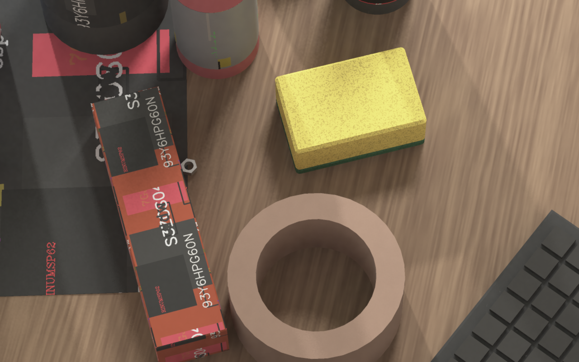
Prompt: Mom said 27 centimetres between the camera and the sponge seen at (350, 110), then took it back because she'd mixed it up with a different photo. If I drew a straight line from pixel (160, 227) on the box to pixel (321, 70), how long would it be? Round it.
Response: 15 centimetres

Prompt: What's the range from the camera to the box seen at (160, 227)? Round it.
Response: 145 centimetres

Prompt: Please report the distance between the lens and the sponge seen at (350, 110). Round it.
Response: 148 centimetres

